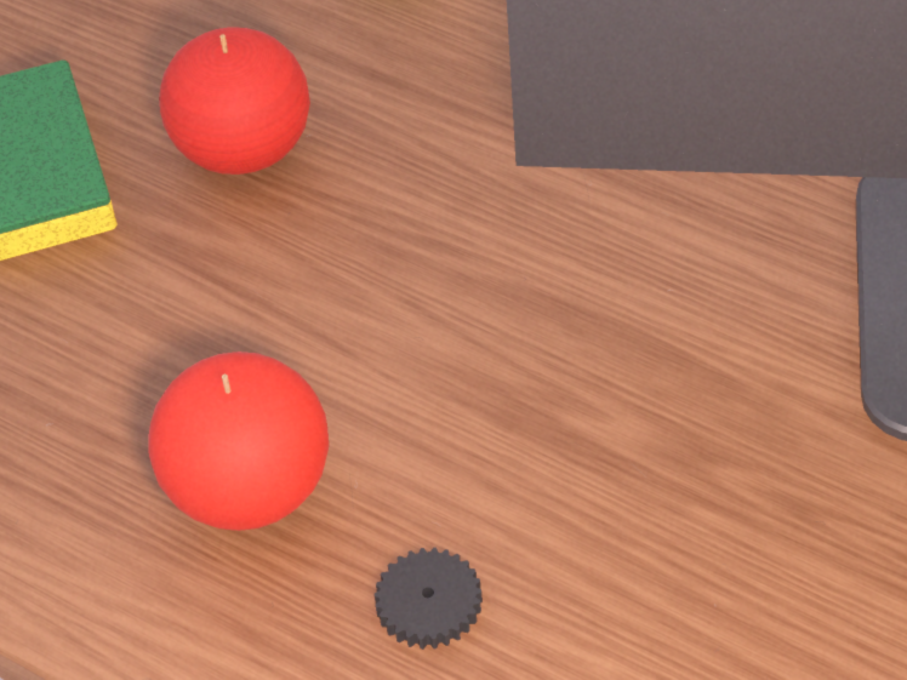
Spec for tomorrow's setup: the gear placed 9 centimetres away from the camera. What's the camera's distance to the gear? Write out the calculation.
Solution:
Real span: about 4.6 cm
Endpoints: (375, 598), (481, 598)
Span in the image = 481 - 375 = 106 px
Focal length: about 2230 px
Distance from the camera = focal length * real span / span in the image = 2230 * 4.6 / 106 = 96.8 cm
